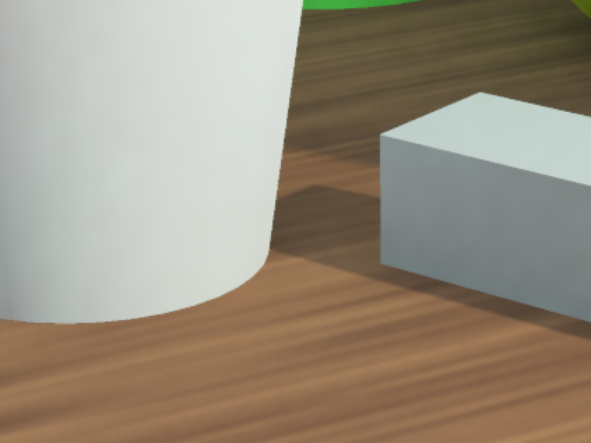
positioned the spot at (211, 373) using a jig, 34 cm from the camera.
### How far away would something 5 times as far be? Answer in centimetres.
That comes to 170 cm.

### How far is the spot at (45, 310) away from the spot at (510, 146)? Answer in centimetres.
7 cm

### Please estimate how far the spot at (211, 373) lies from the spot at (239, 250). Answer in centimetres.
Straight line: 3 cm.

